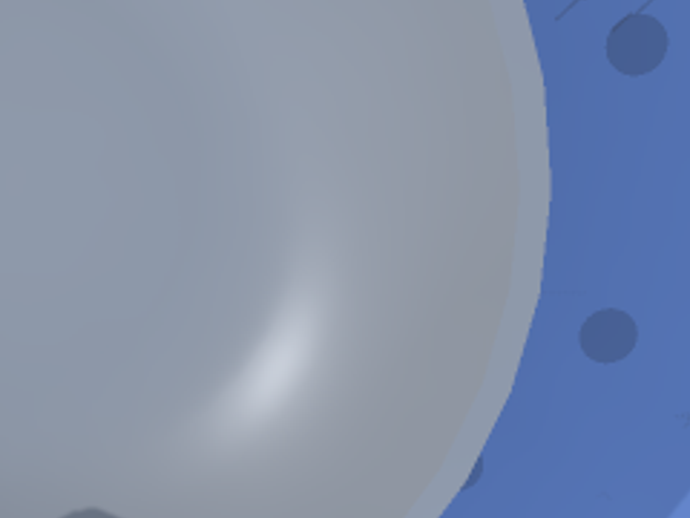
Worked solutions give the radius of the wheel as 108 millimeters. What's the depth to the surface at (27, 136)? 117 millimeters or so.
